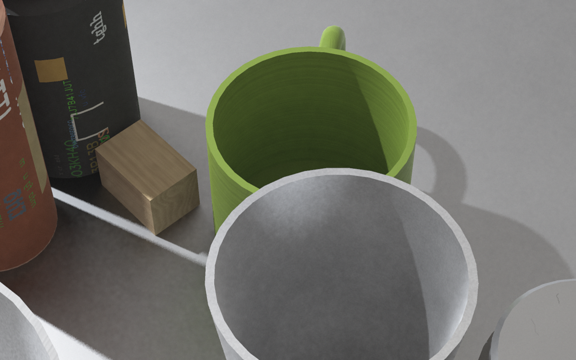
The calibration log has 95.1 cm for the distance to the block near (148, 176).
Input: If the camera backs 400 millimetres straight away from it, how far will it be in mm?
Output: 1351 millimetres
